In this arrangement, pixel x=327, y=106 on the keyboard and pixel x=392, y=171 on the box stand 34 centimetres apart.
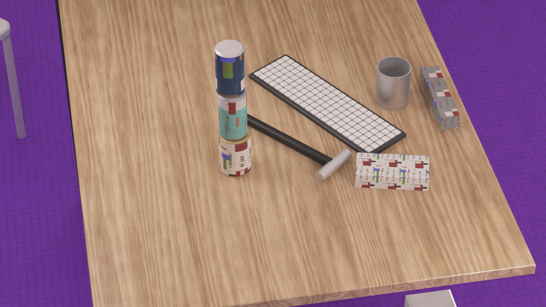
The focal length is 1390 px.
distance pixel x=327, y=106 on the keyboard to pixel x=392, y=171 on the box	34 centimetres.
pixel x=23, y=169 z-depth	507 centimetres.
